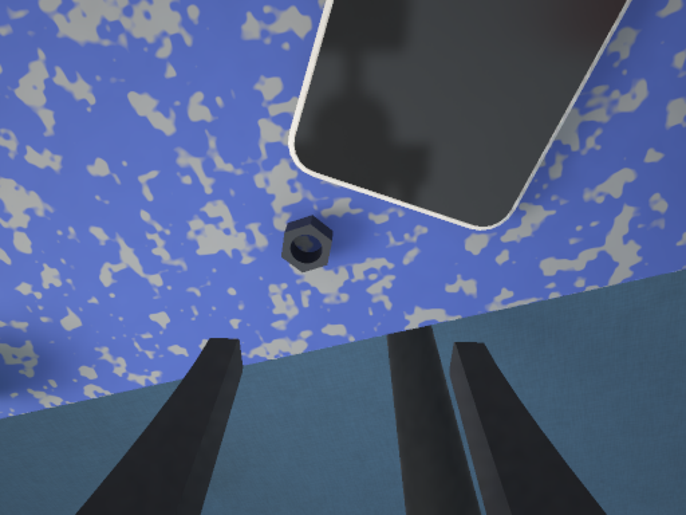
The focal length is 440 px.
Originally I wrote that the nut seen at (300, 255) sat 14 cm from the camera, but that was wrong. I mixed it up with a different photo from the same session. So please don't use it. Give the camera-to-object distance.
15 cm
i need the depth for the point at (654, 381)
127 cm
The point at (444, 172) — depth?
14 cm
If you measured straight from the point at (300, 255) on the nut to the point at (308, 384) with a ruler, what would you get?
121 cm
